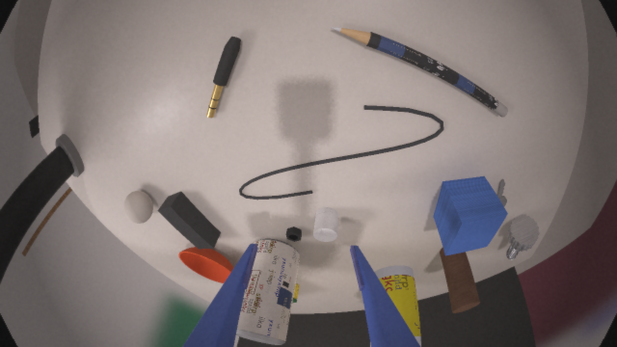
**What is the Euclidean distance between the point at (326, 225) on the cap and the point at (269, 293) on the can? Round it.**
10 cm

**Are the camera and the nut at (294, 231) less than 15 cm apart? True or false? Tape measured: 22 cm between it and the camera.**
false

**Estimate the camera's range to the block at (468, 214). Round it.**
13 cm

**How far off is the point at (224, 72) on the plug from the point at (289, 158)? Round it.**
8 cm

